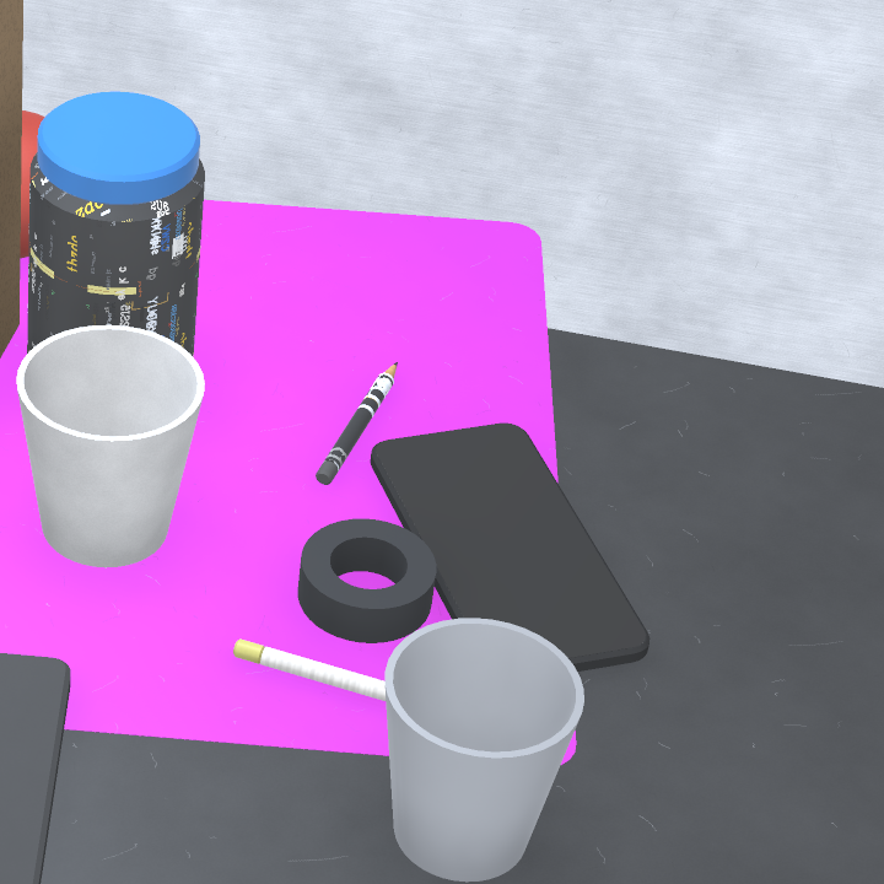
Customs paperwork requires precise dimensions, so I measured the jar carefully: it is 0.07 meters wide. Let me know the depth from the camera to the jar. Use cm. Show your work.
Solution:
Actual span = 7.0 cm (your figure)
Edge pixels: (30, 221), (200, 225)
Span in pixels = √((200 − 30)² + (225 − 221)²) = 170 px
Focal length ≈ 2710 px
Distance from the camera = focal length × actual span / span in pixels = 2710 × 7.0 / 170 = 111.6 cm
